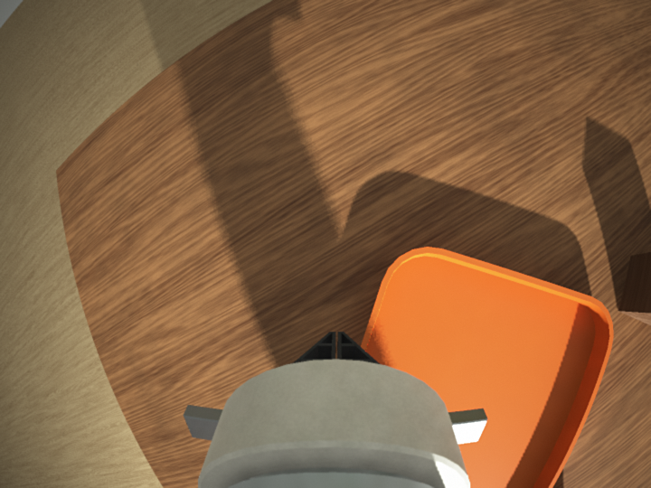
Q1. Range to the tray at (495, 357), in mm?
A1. 184 mm

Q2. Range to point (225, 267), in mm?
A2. 230 mm

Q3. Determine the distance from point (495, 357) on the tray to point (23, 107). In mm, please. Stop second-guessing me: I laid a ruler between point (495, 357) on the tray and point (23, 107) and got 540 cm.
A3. 5400 mm

